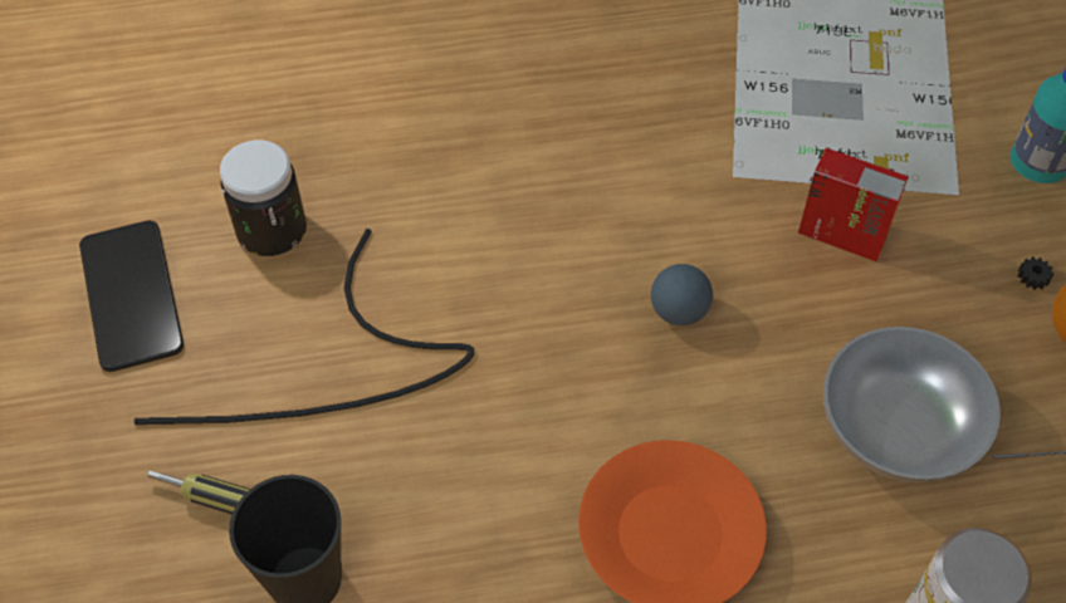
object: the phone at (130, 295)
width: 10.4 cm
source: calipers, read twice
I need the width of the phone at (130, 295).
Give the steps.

Real size = 10.4 cm (given)
Answer: 10.4 cm
